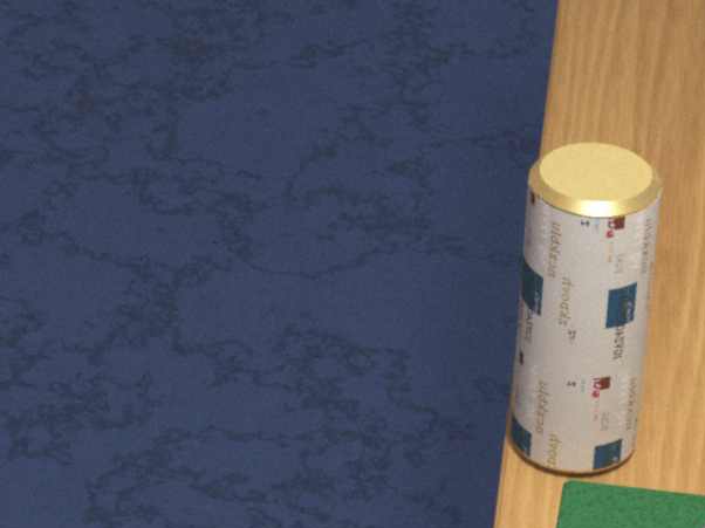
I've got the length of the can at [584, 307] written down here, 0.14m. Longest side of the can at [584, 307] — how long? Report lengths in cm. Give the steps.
Real size = 14.0 cm, as given
So the length is 14.0 cm.
